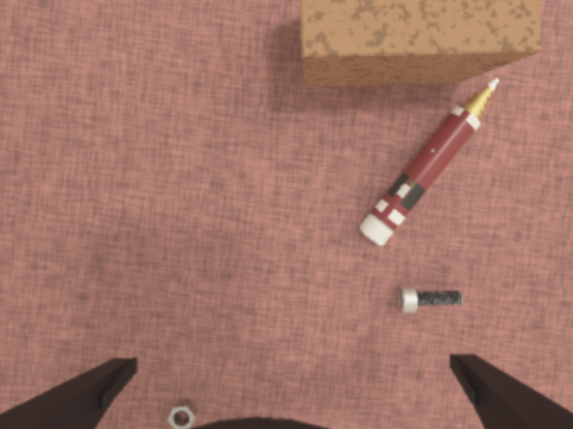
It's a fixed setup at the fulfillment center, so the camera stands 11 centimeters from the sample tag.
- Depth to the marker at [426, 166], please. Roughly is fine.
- about 20 centimeters
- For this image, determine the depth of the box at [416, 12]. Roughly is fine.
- about 13 centimeters
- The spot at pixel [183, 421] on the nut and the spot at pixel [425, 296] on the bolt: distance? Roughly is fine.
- about 15 centimeters
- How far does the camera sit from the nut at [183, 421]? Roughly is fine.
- about 25 centimeters
